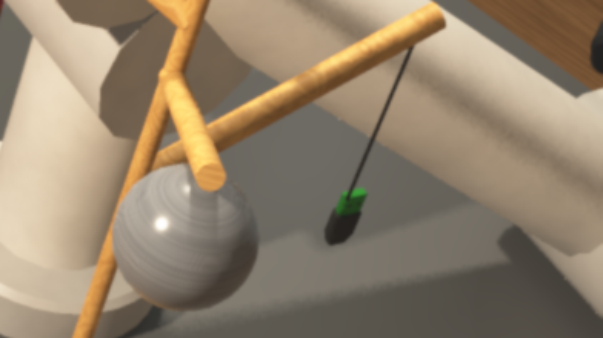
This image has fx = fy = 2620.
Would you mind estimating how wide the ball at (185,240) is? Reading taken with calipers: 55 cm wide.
It looks closer to 55 millimeters, so I'd double-check that 55 cm.

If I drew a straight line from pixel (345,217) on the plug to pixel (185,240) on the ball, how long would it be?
267 millimeters

